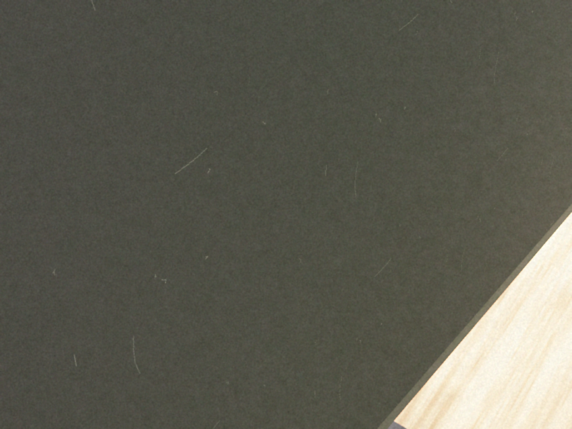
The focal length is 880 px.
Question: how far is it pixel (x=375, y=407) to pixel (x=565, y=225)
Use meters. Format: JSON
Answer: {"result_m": 0.366}

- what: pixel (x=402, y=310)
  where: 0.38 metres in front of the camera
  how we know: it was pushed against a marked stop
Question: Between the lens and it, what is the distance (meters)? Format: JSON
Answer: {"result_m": 0.38}

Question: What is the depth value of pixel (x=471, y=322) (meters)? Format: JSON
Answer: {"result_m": 0.478}

